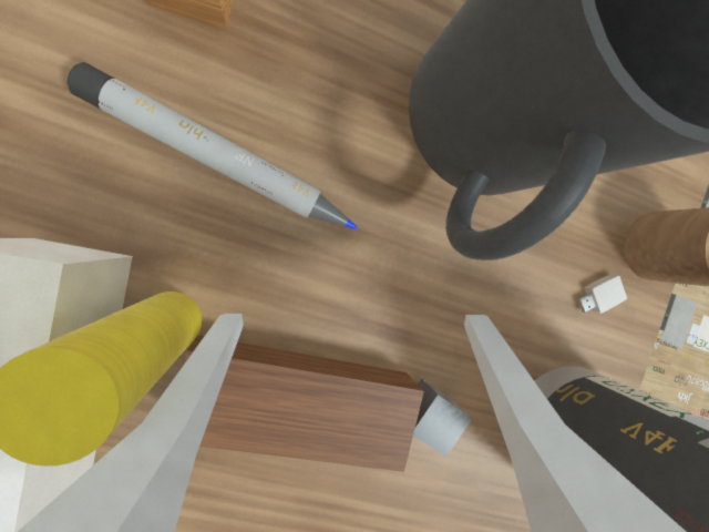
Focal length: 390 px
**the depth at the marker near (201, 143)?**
about 151mm

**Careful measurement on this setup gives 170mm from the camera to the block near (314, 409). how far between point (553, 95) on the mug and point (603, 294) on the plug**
about 152mm

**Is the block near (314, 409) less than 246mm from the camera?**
yes

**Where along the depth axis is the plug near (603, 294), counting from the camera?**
about 215mm

